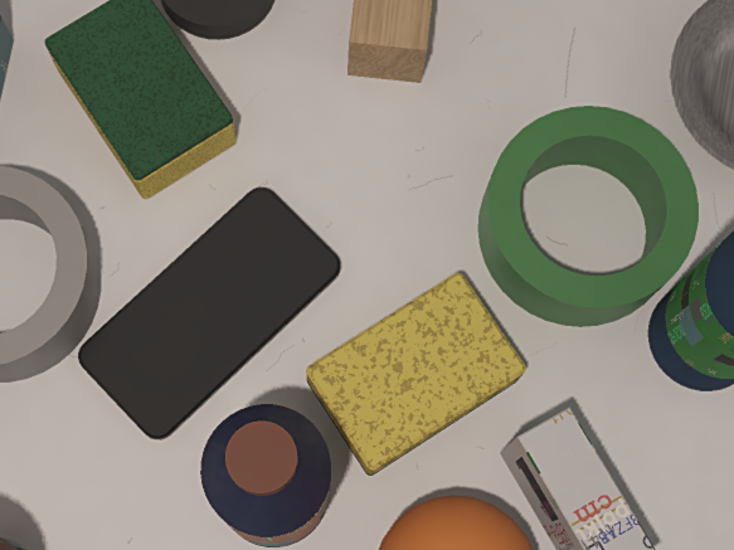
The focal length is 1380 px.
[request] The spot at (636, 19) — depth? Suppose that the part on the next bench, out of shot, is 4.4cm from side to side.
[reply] Roughly 79.7cm from the viewpoint.
